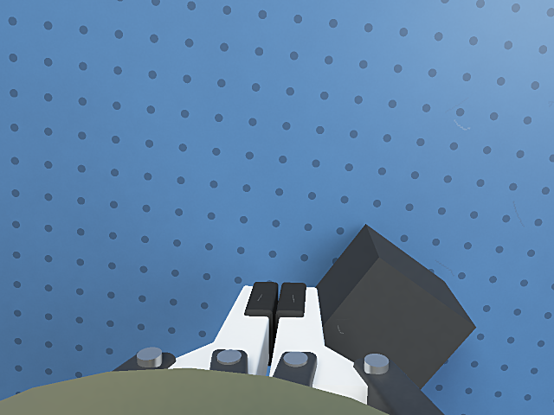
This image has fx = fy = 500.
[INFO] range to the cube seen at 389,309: 0.15m
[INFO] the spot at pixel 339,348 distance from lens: 0.15m
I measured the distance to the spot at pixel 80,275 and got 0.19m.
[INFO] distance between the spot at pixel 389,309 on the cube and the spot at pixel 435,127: 0.07m
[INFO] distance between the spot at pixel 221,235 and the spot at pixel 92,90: 0.07m
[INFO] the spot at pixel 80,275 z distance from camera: 0.19m
